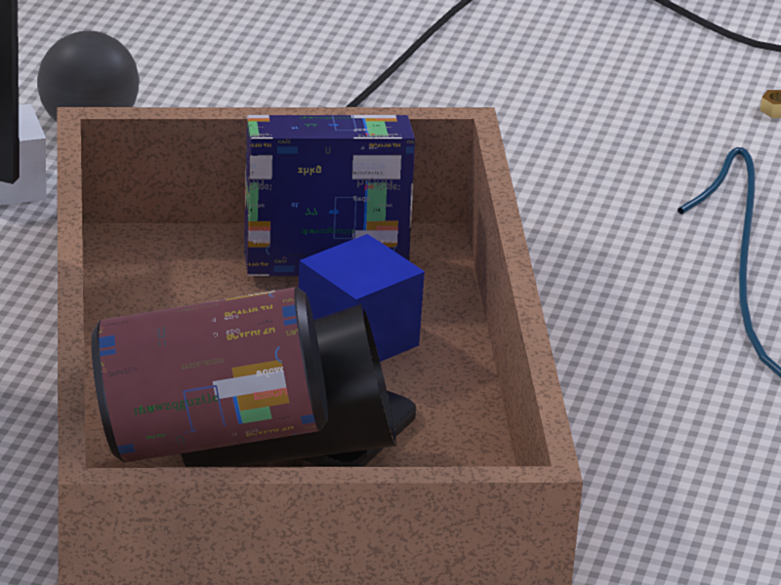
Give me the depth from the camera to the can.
1.59m or so.
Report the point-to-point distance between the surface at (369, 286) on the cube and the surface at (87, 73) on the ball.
Around 0.29m, point to point.
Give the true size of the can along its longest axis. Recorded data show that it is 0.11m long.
It's 0.11m long.
